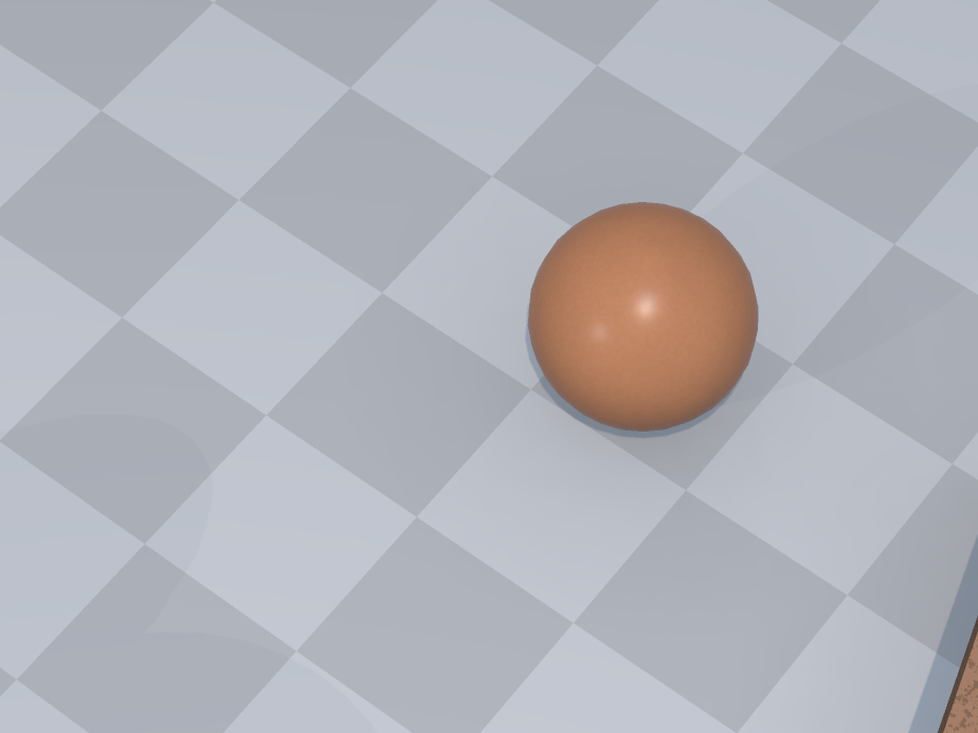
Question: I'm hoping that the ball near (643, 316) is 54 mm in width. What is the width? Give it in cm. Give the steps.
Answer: Distance ≈ 58.9 cm
Edge pixels: (562, 397), (723, 236)
Apparent size = √((723 - 562)² + (397 - 236)²) = 228 px
Focal length ≈ 3200 px
Actual size = distance × apparent size / focal length = 58.9 × 228 / 3200 = 4.2 cm
